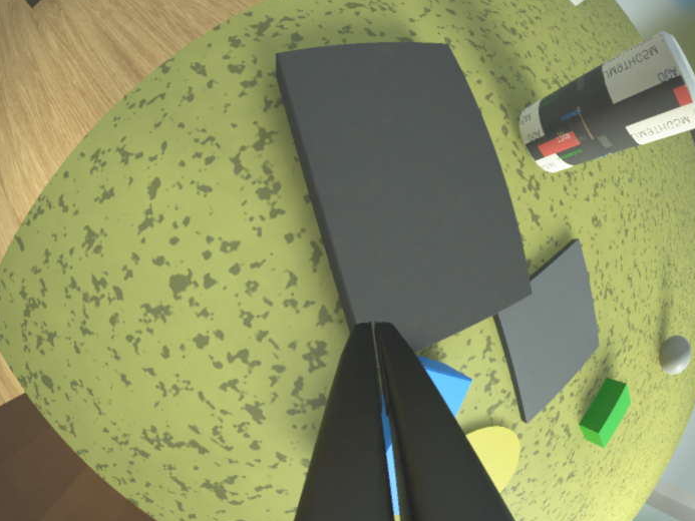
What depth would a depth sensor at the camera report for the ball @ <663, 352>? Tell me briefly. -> Depth: 23 cm.
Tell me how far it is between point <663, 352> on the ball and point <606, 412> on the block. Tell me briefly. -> It's about 20 cm.
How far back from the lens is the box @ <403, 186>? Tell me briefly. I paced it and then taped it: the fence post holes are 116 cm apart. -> 13 cm.
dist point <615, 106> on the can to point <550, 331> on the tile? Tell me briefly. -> Looks like 15 cm.
